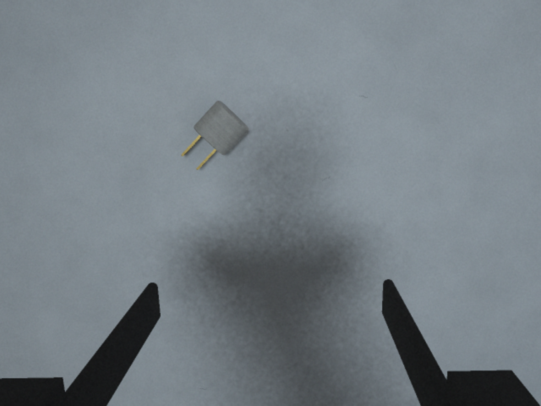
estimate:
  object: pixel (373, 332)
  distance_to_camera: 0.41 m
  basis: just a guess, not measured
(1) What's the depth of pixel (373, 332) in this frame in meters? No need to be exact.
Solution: 0.32 m
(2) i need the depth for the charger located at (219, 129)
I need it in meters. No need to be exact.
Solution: 0.27 m
